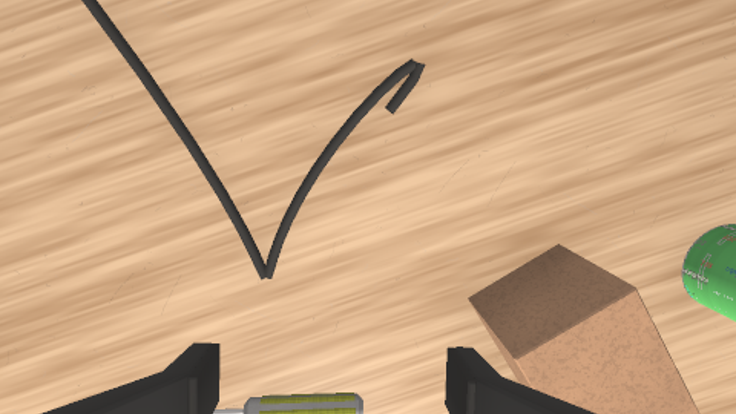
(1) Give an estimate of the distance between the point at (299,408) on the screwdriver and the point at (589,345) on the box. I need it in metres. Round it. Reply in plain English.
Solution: 0.16 m or so.
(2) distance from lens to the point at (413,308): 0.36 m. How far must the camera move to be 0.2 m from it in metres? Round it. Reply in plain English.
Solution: That would be 0.16 m.
